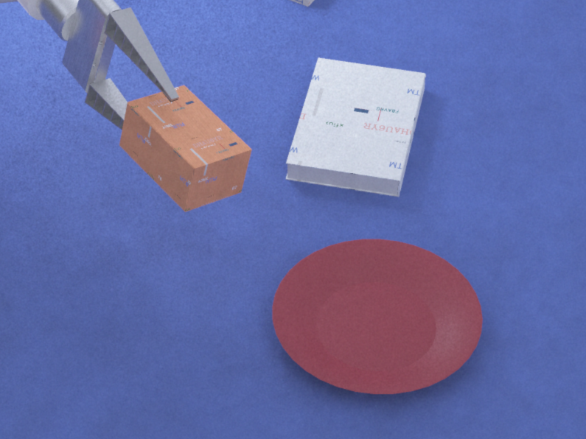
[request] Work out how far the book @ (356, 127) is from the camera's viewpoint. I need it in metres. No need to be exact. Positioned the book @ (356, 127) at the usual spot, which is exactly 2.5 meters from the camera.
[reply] 2.5 meters
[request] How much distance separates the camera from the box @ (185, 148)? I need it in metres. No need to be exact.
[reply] ~2.2 meters
